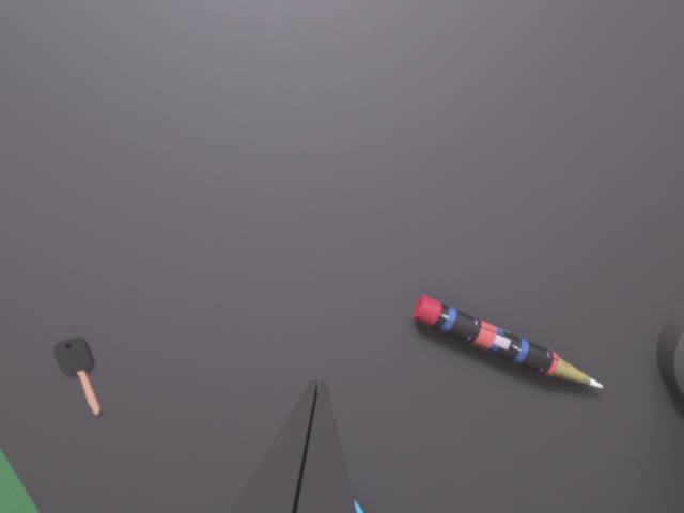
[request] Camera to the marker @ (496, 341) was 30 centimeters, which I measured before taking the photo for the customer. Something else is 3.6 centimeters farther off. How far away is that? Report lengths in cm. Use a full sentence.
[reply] That comes to 33.6 centimeters.
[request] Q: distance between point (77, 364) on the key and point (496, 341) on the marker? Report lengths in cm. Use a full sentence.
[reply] The straight-line distance between point (77, 364) on the key and point (496, 341) on the marker is 29.1 centimeters.
